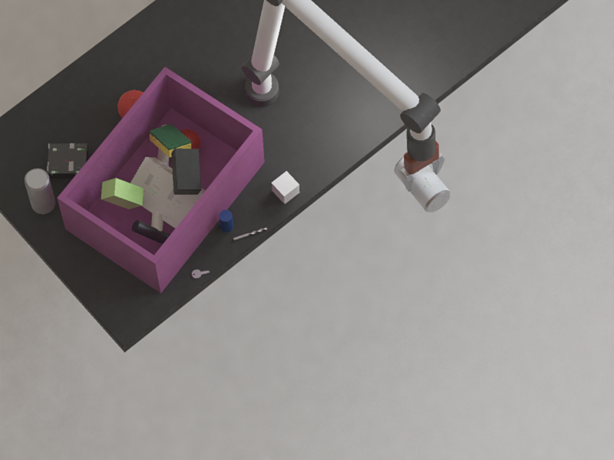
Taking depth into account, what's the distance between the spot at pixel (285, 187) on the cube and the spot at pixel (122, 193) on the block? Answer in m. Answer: 0.36
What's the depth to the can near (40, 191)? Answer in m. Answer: 5.31
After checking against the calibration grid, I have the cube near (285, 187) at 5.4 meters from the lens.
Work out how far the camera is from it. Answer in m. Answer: 5.4
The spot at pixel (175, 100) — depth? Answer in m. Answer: 5.47
